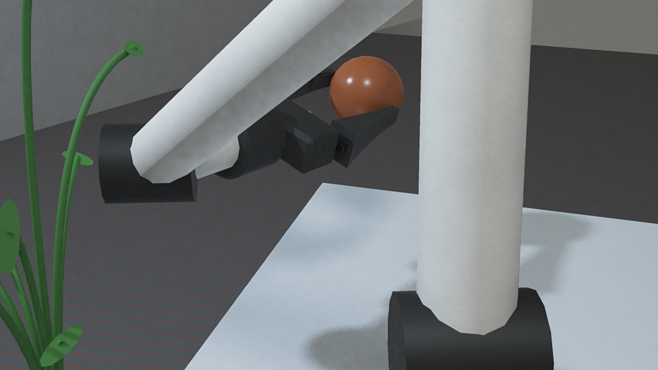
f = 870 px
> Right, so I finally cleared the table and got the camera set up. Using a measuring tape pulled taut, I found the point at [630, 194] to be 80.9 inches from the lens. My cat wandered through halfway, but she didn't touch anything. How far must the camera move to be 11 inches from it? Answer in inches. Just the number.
69.9
